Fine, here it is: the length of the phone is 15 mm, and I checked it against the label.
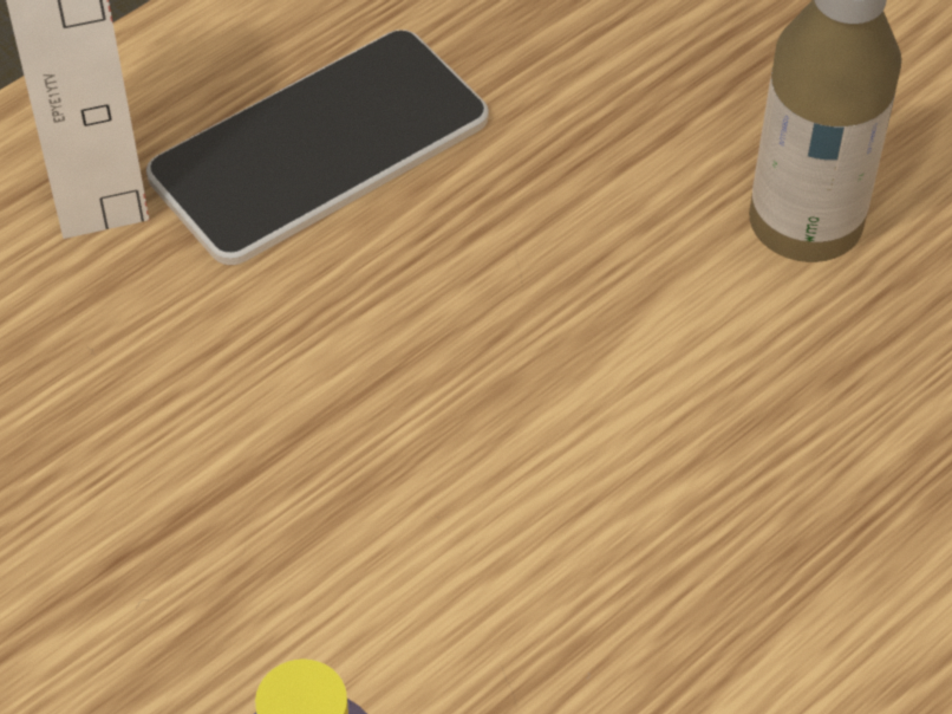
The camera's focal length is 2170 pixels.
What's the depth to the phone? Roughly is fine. 103cm
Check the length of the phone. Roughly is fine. Roughly 15cm. The 15 mm figure must have the wrong number or unit.
